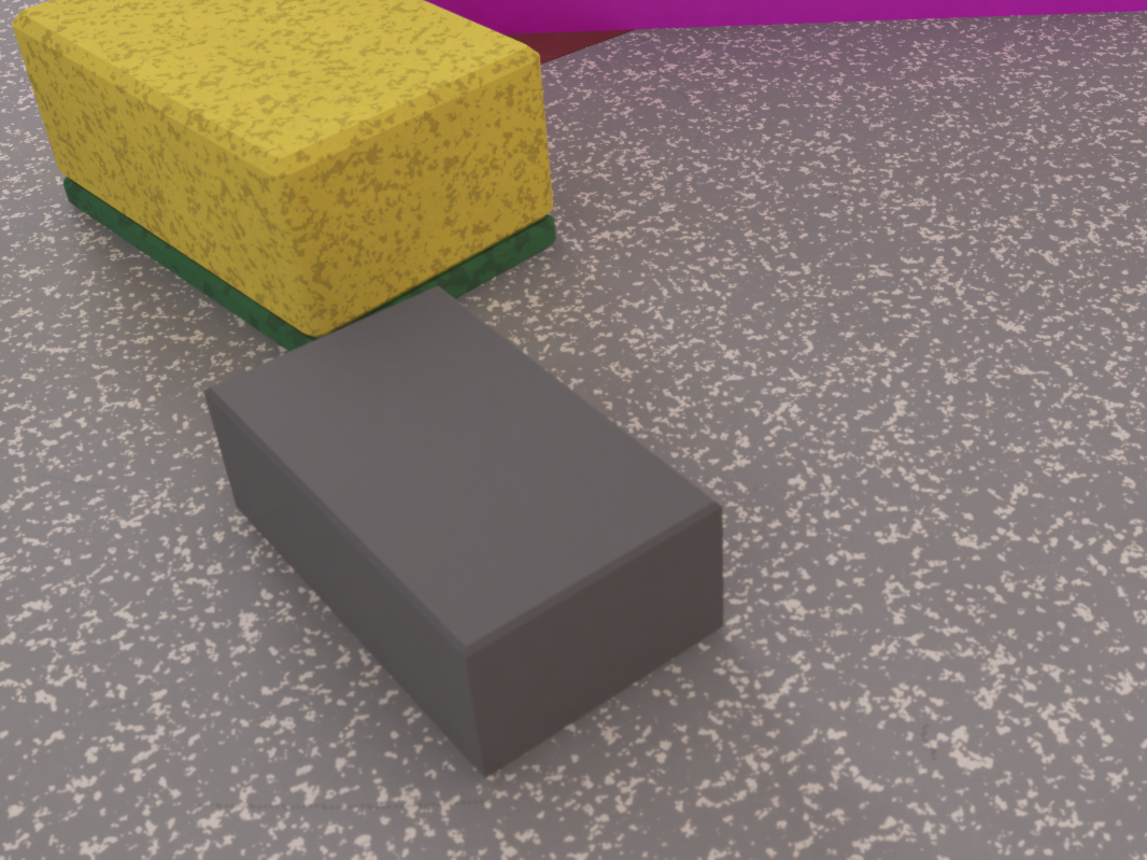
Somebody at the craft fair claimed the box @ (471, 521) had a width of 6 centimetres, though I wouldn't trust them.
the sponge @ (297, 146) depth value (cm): 23.9
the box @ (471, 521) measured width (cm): 4.5
